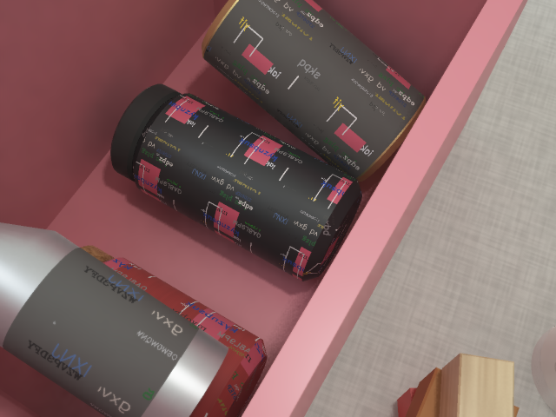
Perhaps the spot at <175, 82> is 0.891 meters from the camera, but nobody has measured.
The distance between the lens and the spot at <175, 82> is 0.45 meters.
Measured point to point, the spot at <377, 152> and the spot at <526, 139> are 0.13 meters apart.
